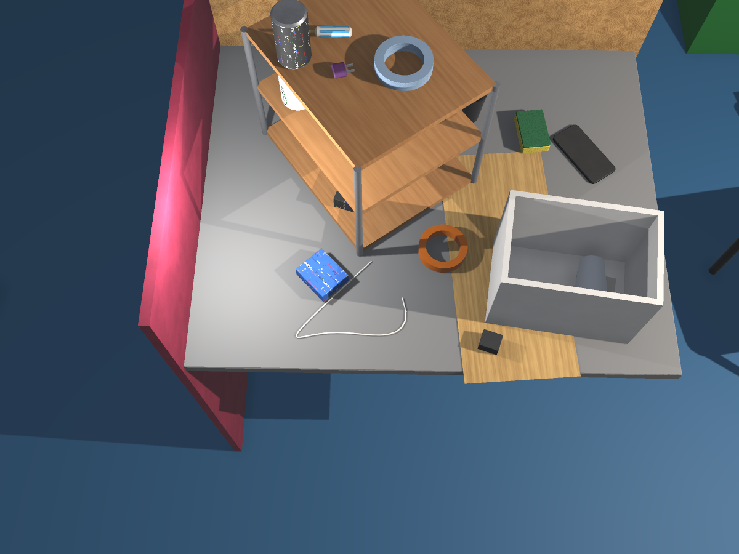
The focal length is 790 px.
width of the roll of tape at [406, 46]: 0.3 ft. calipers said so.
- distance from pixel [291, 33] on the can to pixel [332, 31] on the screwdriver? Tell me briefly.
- 0.4 ft
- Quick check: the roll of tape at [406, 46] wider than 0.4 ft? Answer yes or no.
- no
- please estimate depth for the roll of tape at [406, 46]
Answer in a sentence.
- It's 4.2 ft away.
